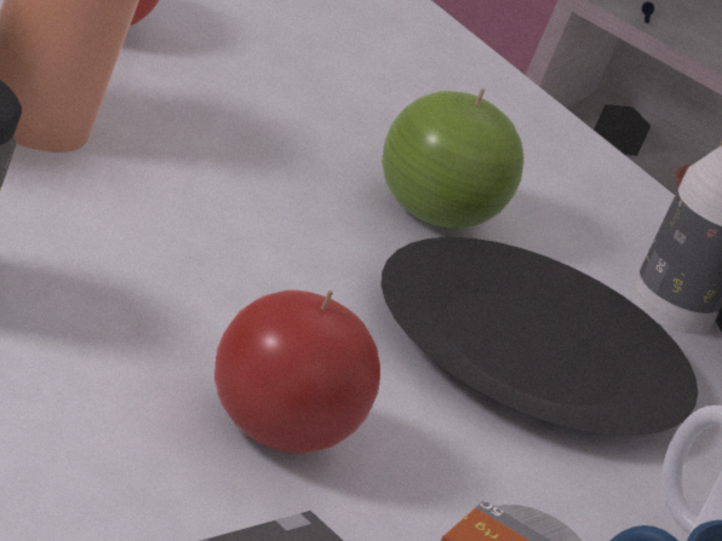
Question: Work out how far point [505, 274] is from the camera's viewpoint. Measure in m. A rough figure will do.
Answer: 1.7 m

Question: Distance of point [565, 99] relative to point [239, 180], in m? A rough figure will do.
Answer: 1.2 m

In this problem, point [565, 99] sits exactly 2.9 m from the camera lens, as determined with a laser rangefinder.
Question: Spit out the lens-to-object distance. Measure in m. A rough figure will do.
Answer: 2.9 m

